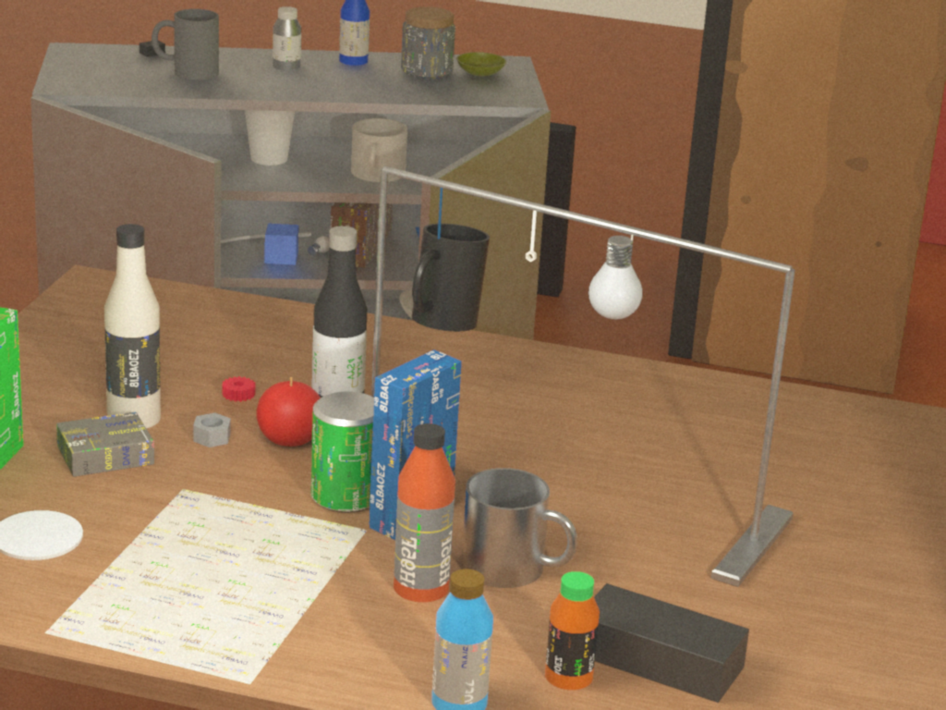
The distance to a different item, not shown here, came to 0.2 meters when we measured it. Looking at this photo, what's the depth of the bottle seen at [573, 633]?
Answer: The depth is 1.84 meters.
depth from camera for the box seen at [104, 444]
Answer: About 2.18 meters from the camera.
